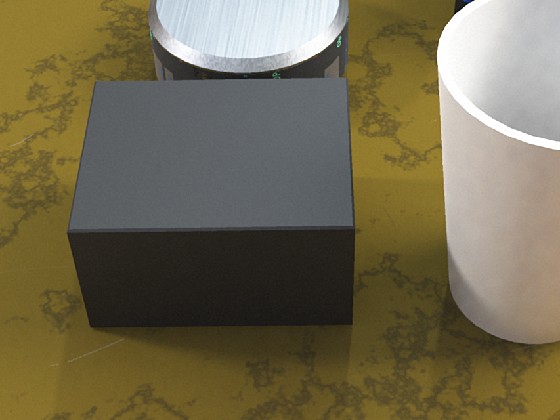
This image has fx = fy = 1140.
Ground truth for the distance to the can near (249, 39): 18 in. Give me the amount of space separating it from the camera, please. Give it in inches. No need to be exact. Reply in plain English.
That's 18 in.
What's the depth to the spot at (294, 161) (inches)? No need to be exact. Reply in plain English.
Depth: 15 in.
